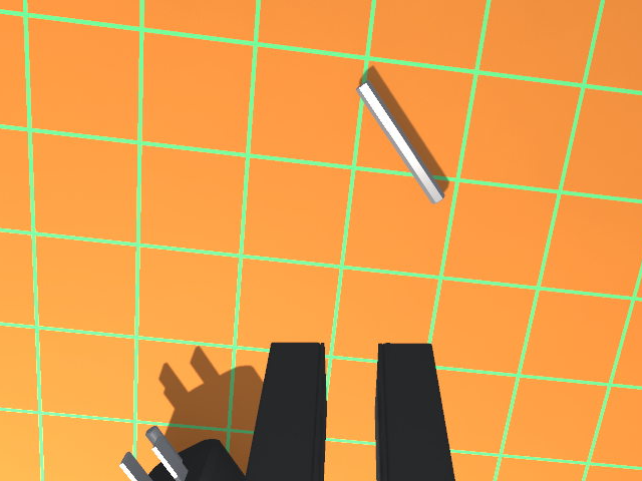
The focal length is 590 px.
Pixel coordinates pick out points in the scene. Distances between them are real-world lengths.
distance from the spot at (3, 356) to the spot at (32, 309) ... 2.2 centimetres
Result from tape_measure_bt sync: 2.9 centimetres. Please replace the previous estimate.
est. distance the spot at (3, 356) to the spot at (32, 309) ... 2.9 centimetres
